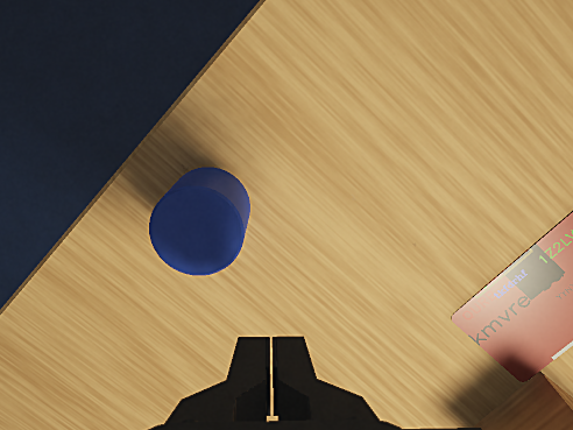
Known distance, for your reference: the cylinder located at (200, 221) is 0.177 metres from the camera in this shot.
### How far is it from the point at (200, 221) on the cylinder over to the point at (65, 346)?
Roughly 0.116 metres.

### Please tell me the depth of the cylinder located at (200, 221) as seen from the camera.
0.177 metres.

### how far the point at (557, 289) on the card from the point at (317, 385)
Roughly 0.154 metres.

